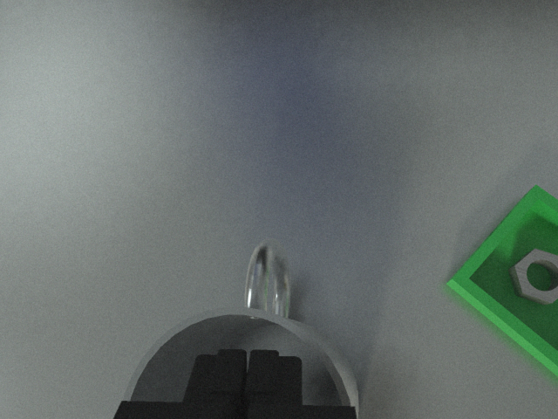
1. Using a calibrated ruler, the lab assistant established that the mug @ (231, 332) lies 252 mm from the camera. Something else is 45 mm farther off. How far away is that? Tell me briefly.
It works out to 297 mm.
